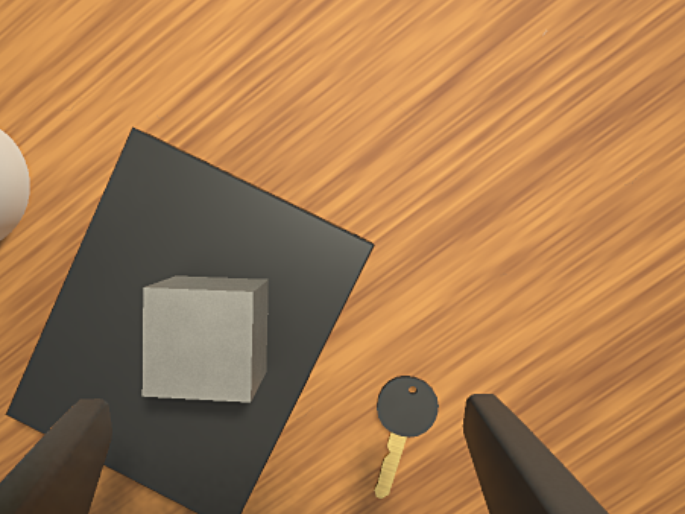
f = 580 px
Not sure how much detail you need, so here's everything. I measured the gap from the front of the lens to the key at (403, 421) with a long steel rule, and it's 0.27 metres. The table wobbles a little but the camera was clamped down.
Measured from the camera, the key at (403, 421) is 0.27 metres away.
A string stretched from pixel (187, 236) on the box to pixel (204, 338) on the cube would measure 0.056 metres.
